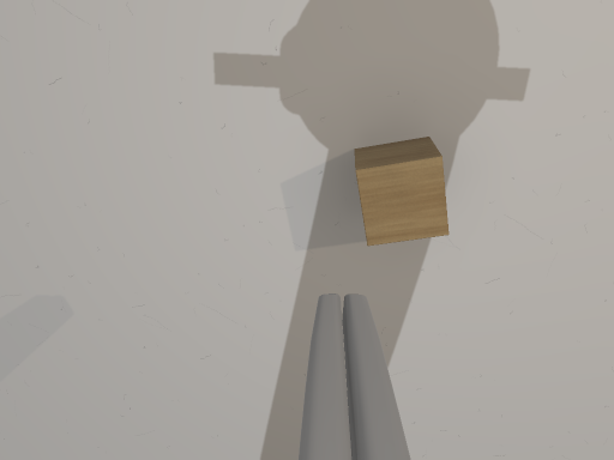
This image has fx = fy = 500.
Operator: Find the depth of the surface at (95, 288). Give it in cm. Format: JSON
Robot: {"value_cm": 27.4}
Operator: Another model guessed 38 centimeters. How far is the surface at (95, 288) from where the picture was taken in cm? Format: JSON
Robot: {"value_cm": 27.4}
